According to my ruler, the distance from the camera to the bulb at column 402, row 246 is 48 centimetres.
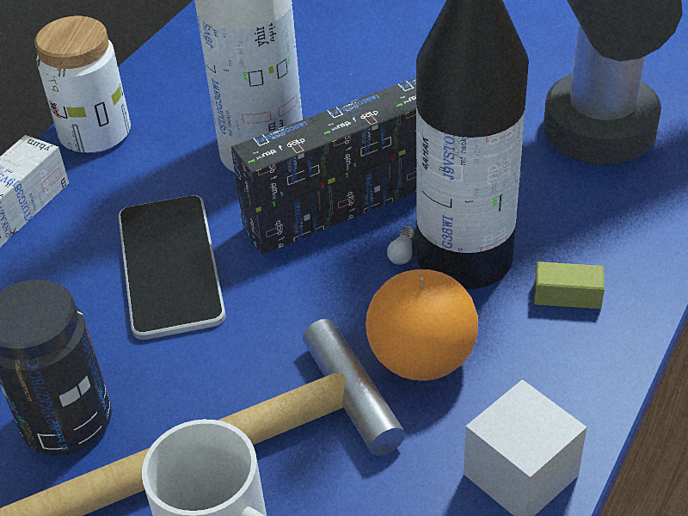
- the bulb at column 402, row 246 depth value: 48 centimetres
